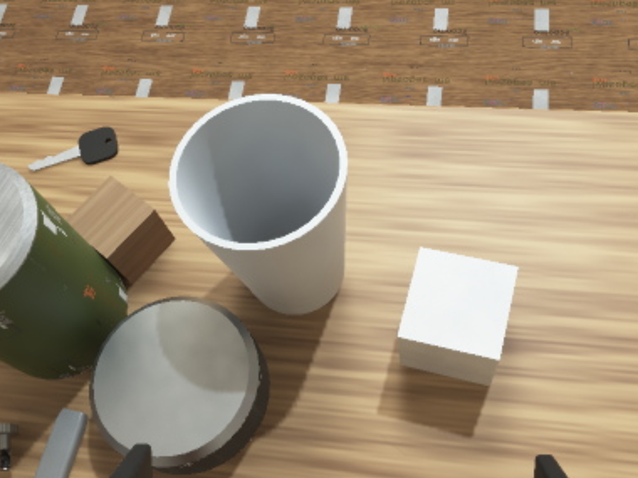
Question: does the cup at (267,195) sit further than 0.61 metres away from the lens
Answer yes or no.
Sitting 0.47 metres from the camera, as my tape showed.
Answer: No.

